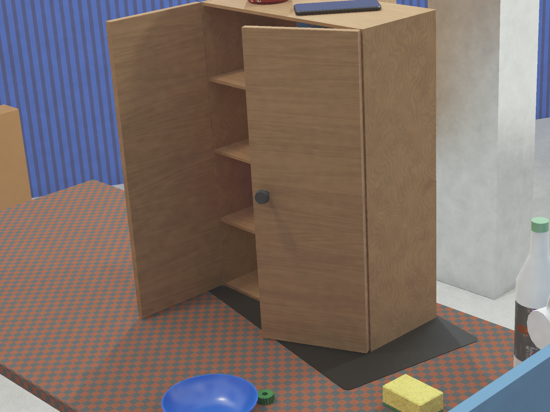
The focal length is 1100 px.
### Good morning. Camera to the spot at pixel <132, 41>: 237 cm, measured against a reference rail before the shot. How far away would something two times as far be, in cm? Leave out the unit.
474

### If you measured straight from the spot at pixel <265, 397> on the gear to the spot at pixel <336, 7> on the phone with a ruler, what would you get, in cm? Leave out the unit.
82

